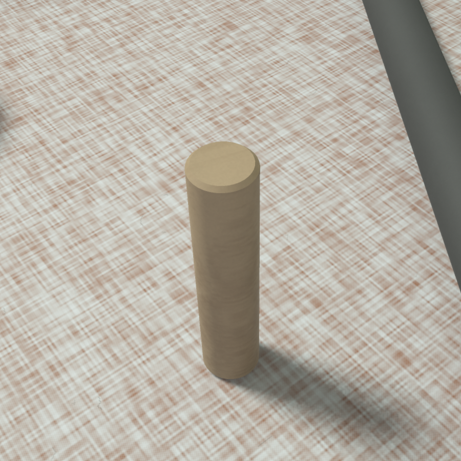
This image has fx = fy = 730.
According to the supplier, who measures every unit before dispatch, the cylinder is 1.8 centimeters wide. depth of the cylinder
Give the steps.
True size ≈ 1.8 cm (your figure)
Edge pixels: (193, 260), (259, 260)
Size in pixels = 259 − 193 = 66 px
Depth = focal length × true size ÷ size in pixels = 730 × 1.8 ÷ 66 = 19.9 cm
